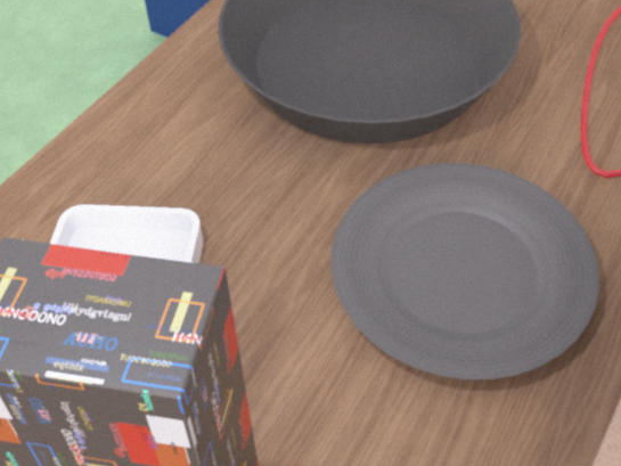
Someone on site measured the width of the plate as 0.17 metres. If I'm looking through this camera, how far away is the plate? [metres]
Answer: 0.568
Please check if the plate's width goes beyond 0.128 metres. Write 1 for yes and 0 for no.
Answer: 1
